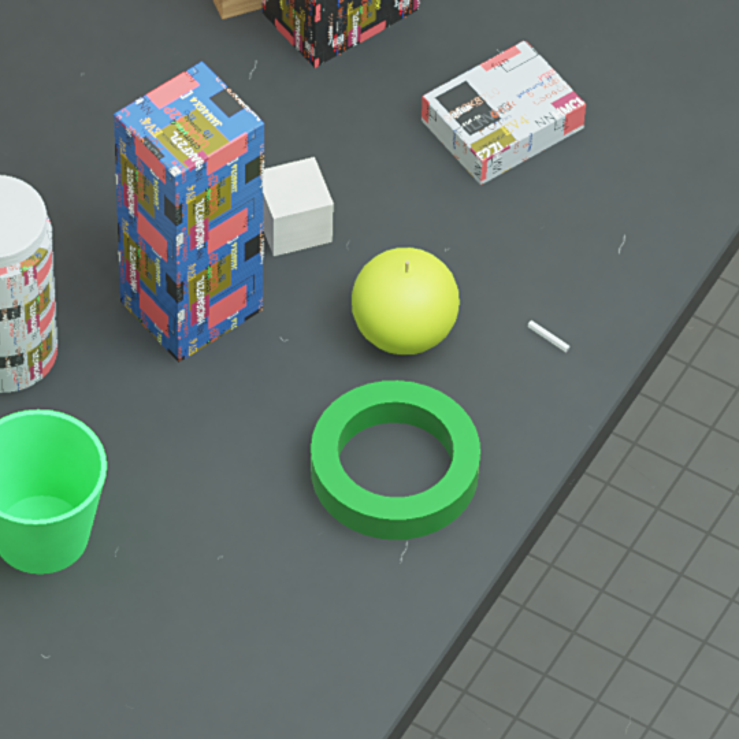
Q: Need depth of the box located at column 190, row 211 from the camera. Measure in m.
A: about 2.92m
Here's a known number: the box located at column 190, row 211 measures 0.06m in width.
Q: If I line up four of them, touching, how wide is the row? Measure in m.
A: 0.24m
